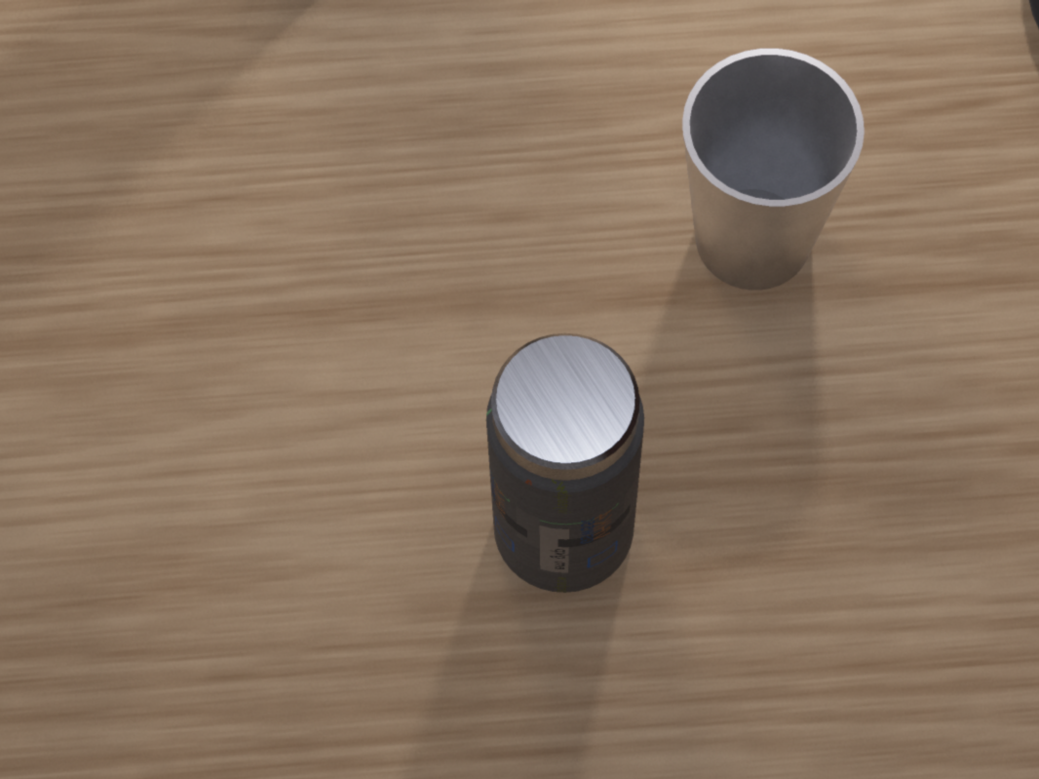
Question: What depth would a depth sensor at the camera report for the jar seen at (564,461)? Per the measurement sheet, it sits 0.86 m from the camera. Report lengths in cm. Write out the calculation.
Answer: Distance from the camera = 86.0 cm, as given
There's nothing to calculate: the depth is 86.0 cm.
